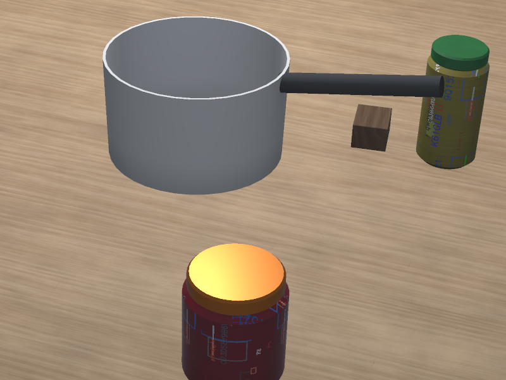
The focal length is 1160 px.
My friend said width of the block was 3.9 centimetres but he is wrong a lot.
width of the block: 4 centimetres
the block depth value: 129.9 centimetres
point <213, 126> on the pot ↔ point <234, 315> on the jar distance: 31.2 centimetres
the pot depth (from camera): 117.9 centimetres
